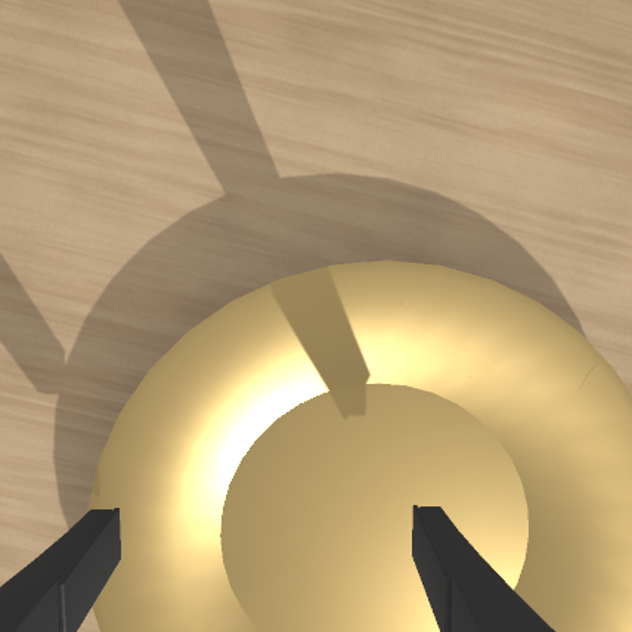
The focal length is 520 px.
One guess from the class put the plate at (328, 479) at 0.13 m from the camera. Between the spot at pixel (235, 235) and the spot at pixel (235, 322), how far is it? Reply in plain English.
I get 0.03 m.
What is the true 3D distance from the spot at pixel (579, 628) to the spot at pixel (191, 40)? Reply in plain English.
That's roughly 0.22 m.
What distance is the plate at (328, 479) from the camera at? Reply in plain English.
It's 0.167 m away.
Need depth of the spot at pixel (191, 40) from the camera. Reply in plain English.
The depth is 0.154 m.
